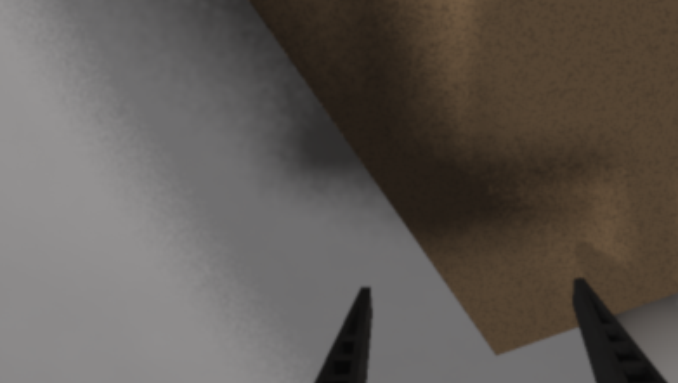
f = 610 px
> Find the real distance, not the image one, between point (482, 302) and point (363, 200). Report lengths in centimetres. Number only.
6.5
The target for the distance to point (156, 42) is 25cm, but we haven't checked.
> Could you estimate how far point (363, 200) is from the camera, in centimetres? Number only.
26.3
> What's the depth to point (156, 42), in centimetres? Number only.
23.8
